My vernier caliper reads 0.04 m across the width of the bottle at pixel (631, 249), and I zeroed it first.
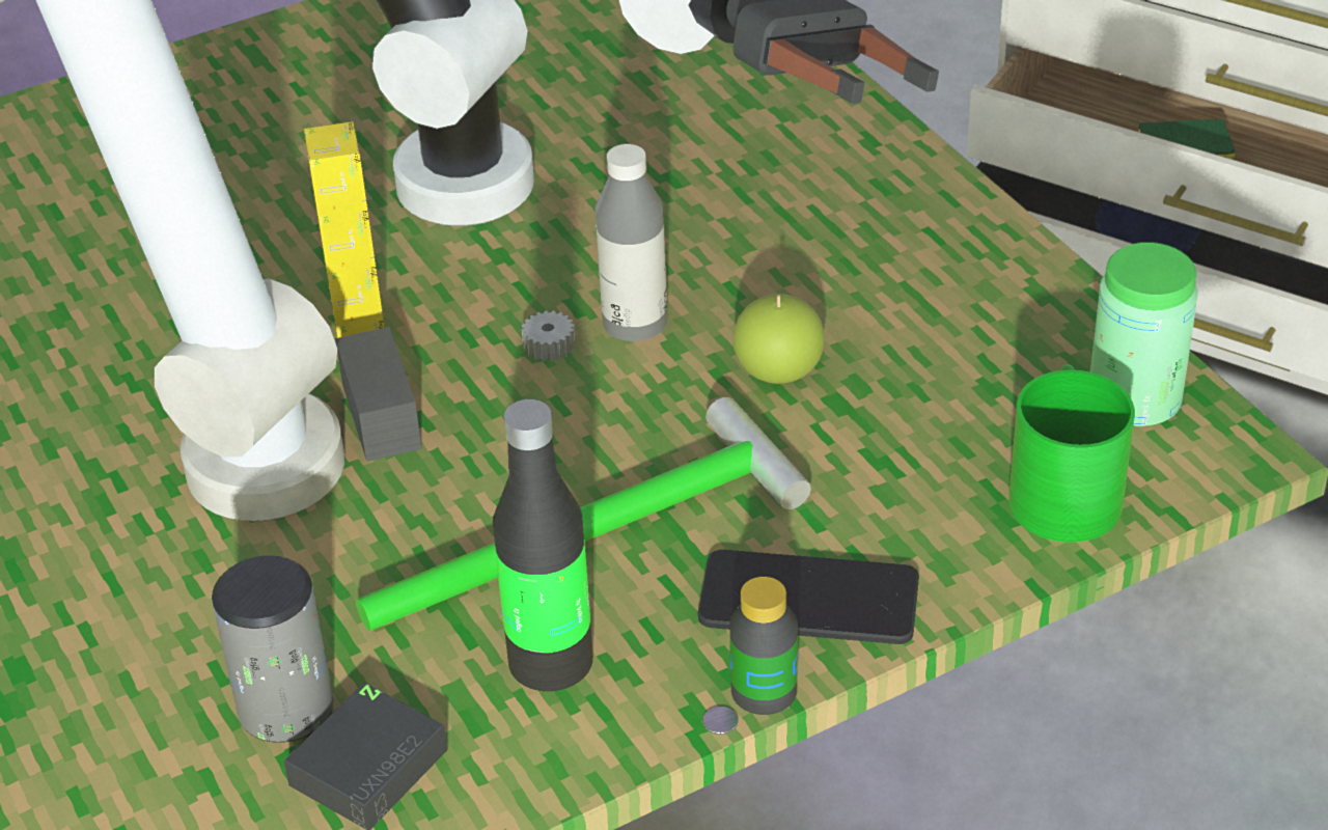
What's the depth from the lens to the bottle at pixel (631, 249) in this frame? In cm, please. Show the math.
Physical span = 4.0 cm (given)
Edges: (598, 244), (663, 241)
Span in pixels = sqrt((663 - 598)^2 + (244 - 241)^2) = 65 px
Focal length: about 2400 px
Depth = focal length * physical span / span in pixels = 2400 * 4.0 / 65 = 147.7 cm
